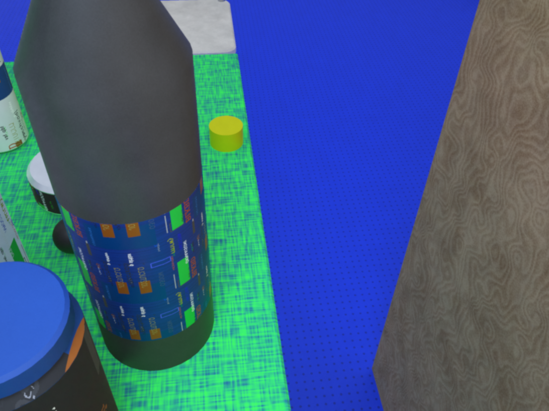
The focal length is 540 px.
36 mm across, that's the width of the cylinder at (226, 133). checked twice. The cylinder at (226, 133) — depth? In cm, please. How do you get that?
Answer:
True size ≈ 3.6 cm, as given
Endpoints: (209, 134), (242, 134)
Apparent size = 242 - 209 = 33 px
Depth = focal length * true size / apparent size = 540 * 3.6 / 33 = 58.9 cm
